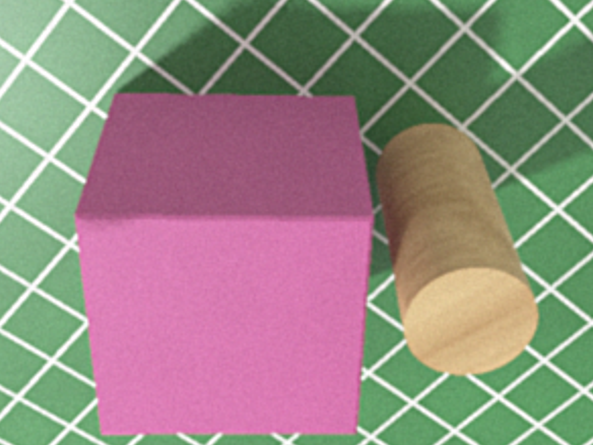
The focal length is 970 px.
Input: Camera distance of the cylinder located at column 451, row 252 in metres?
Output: 0.169 metres
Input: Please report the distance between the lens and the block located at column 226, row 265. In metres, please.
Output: 0.169 metres
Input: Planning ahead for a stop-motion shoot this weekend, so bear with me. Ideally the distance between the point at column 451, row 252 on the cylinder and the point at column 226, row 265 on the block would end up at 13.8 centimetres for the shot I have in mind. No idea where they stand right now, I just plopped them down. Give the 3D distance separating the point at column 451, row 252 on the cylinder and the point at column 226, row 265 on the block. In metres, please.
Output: 0.039 metres
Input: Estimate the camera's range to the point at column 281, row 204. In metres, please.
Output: 0.168 metres
